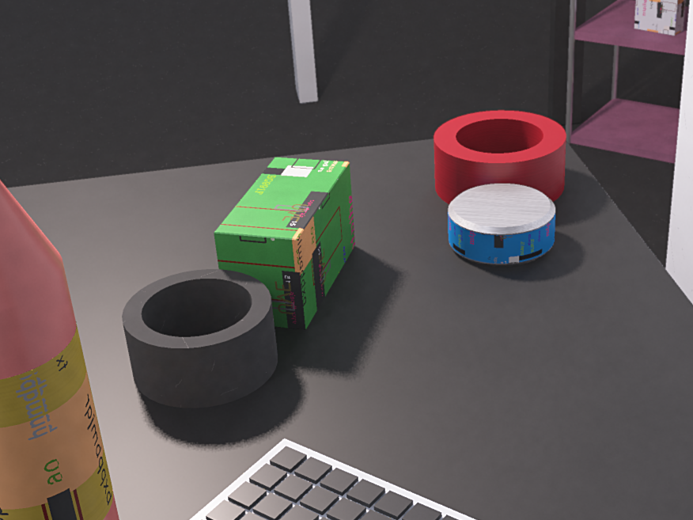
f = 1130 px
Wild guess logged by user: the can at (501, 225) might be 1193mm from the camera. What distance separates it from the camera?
874mm.
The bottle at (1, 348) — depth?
522mm.
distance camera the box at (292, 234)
795mm.
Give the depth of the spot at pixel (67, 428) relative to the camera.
562mm.
